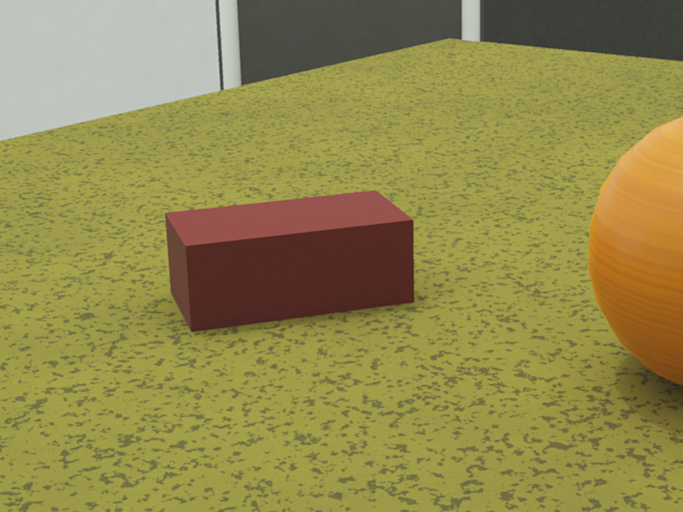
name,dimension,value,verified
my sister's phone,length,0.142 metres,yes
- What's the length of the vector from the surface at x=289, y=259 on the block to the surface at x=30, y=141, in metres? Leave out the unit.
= 0.257
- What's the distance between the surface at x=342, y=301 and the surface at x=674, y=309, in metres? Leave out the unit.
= 0.109
